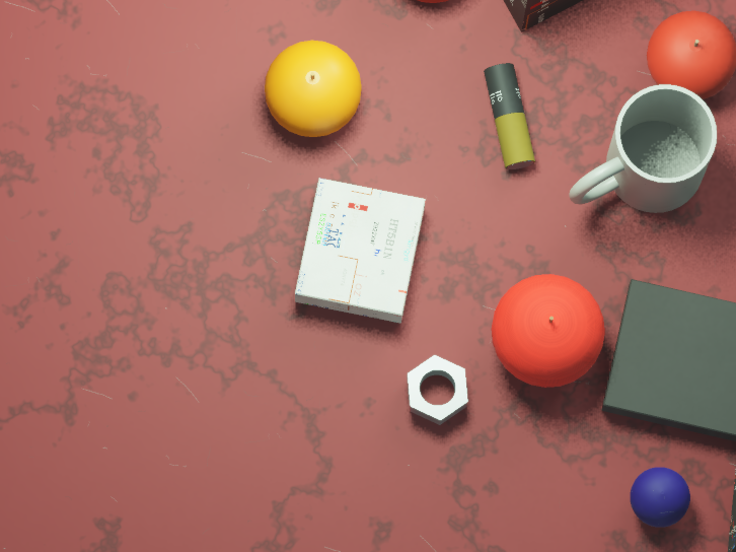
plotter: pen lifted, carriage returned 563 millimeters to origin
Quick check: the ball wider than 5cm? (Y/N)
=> N.
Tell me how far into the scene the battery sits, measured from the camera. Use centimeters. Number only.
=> 272
